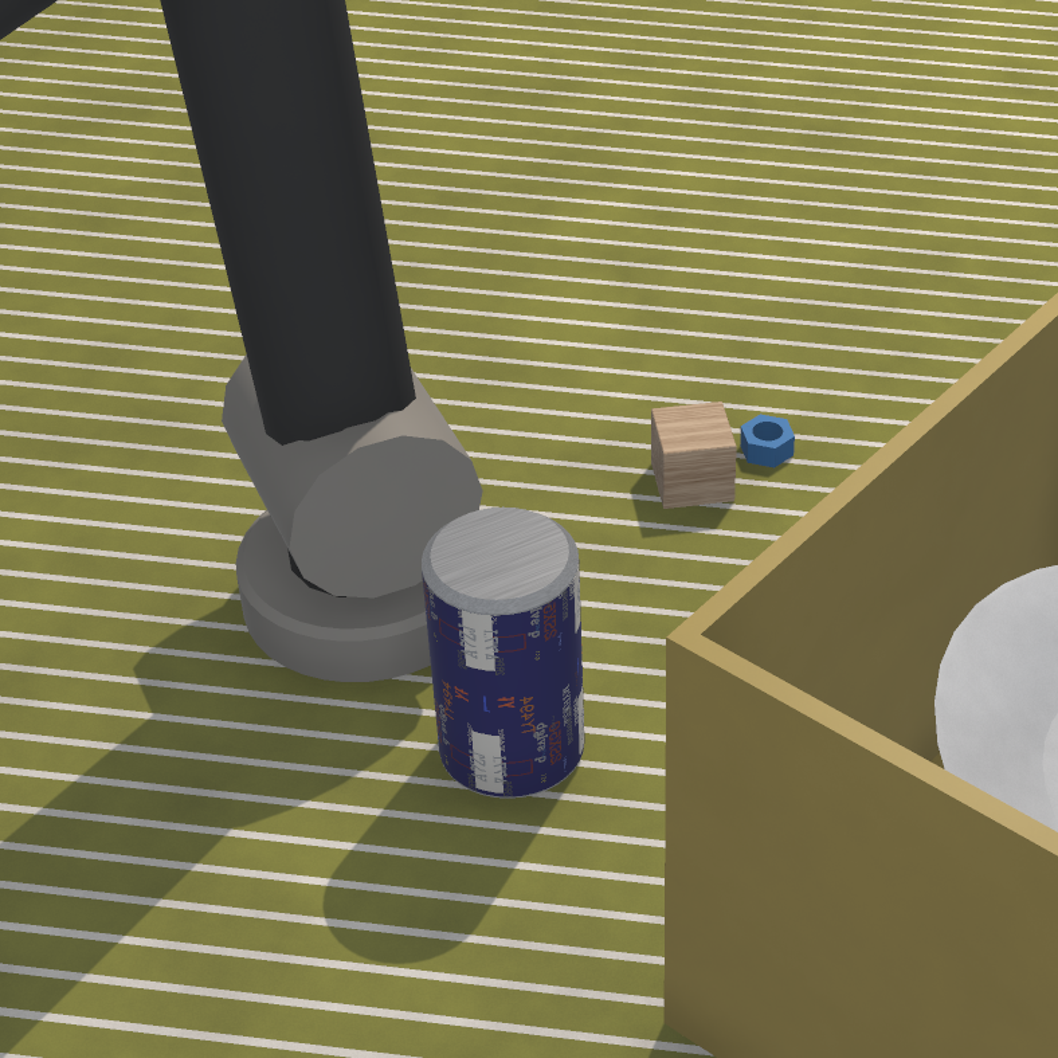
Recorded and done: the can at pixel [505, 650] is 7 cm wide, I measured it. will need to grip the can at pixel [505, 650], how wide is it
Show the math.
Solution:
Real size ≈ 7.0 cm (from the question)
No estimate is needed, so the answer is 7.0 cm.
